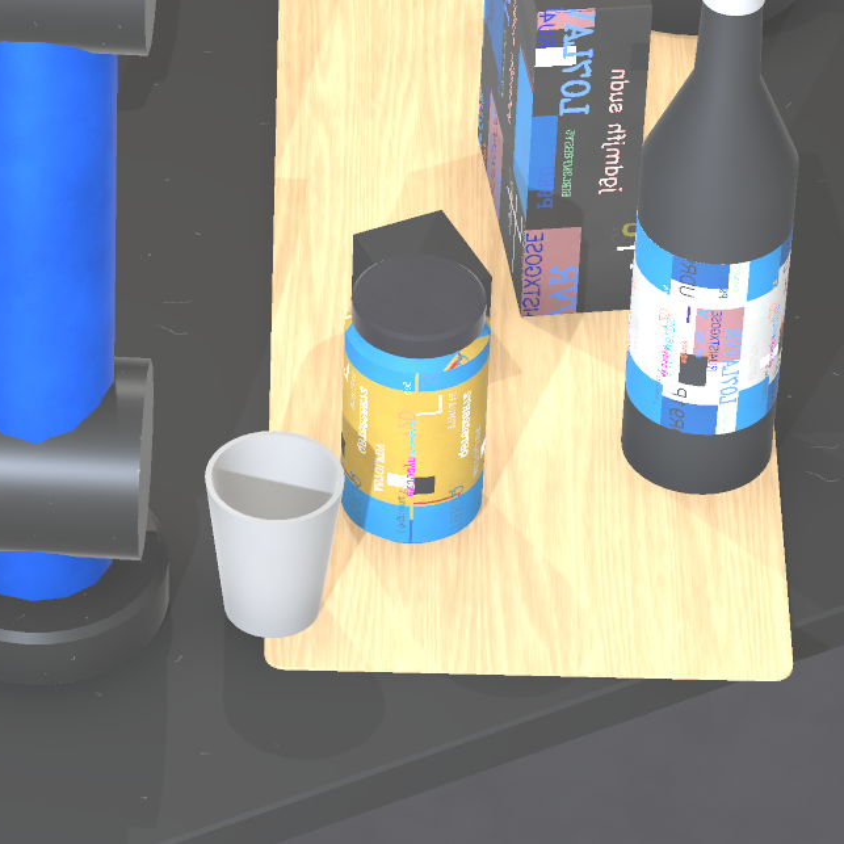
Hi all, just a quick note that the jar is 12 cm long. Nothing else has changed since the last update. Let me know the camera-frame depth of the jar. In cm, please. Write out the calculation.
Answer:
Physical size = 12.0 cm (from the question)
Edge pixels: (411, 543), (419, 255)
Size in the image = √((419 − 411)² + (543 − 255)²) = 288 px
Focal length ≈ 5770 px
Depth = focal length × physical size / size in the image = 5770 × 12.0 / 288 = 240.4 cm
